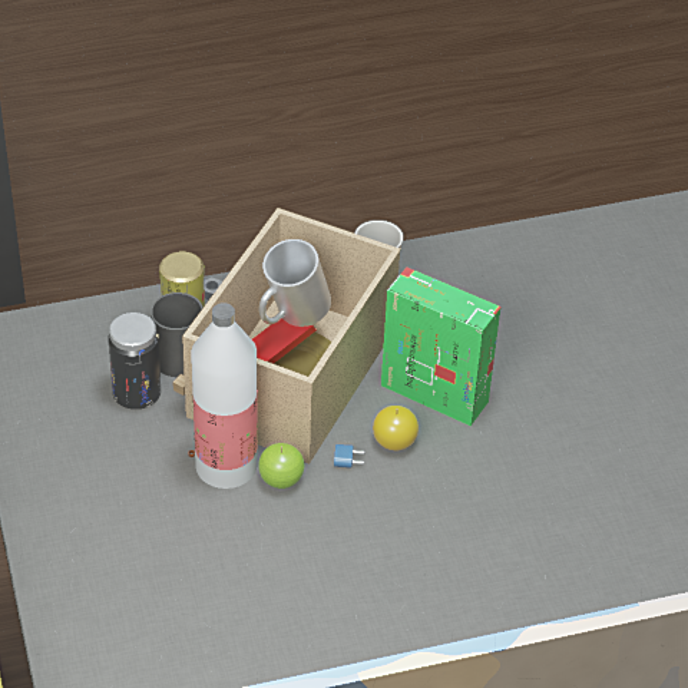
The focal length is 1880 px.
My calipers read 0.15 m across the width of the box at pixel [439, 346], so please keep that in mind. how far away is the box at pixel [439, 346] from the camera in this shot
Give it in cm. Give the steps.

Physical size ≈ 15.0 cm, as given
Edges: (385, 324), (492, 369)
Size in pixels = √((492 − 385)² + (369 − 324)²) = 116 px
Depth = focal length × physical size ÷ size in pixels = 1880 × 15.0 ÷ 116 = 243.1 cm
